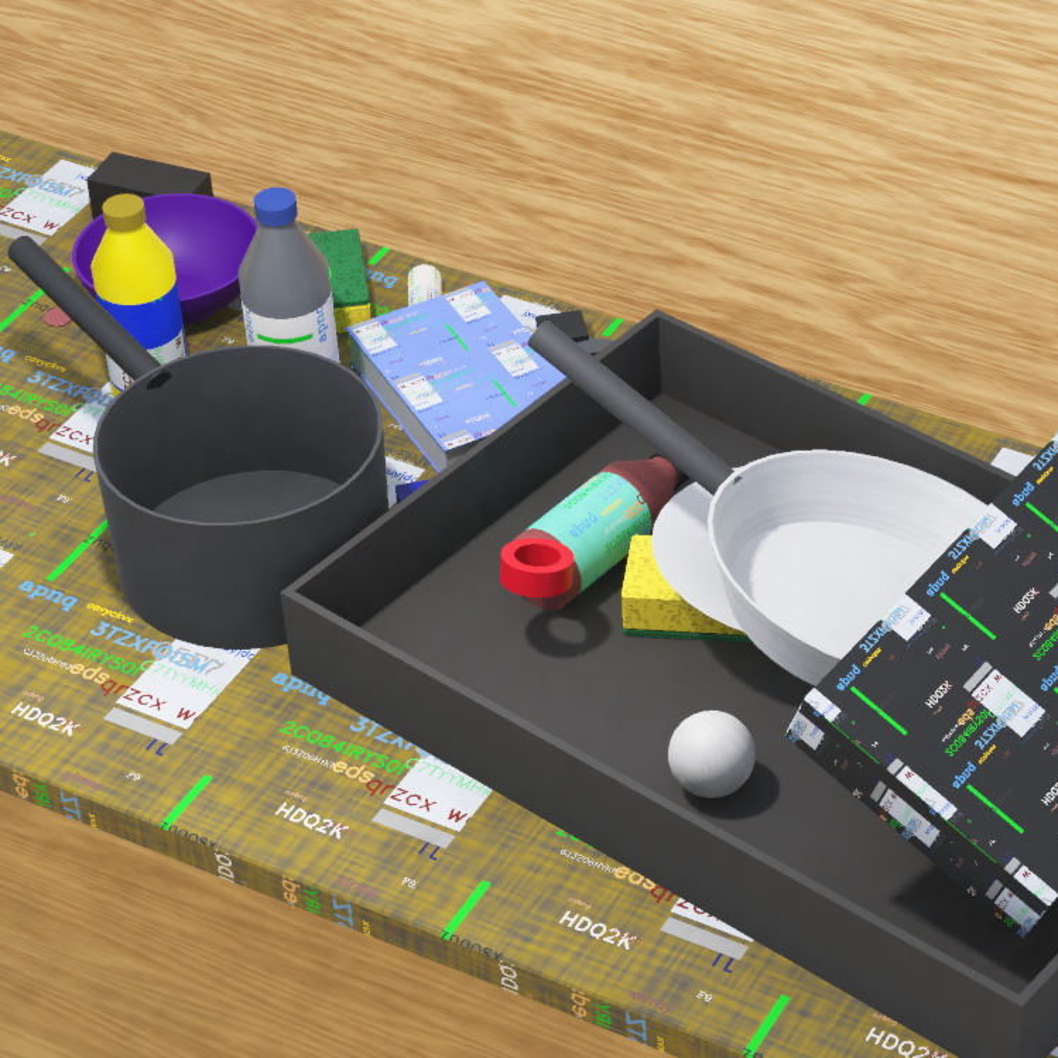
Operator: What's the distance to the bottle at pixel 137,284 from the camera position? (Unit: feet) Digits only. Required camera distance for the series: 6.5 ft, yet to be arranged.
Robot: 7.8
